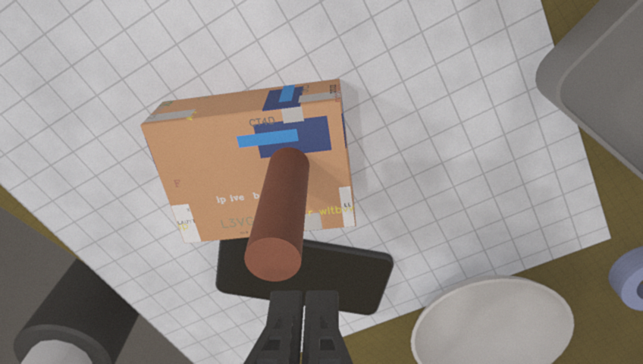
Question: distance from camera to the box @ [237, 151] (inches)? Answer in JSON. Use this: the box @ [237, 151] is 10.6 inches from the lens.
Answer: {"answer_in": 10.6}

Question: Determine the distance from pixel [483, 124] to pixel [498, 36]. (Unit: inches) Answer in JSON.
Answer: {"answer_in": 2.3}

